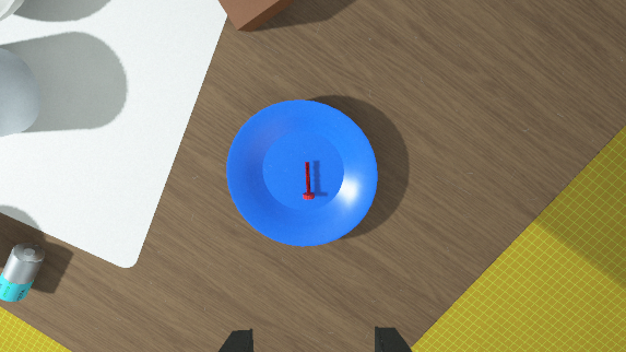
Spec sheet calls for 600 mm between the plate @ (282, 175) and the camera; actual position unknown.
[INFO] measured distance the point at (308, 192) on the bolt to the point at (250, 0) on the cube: 192 mm
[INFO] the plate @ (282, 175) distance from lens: 462 mm
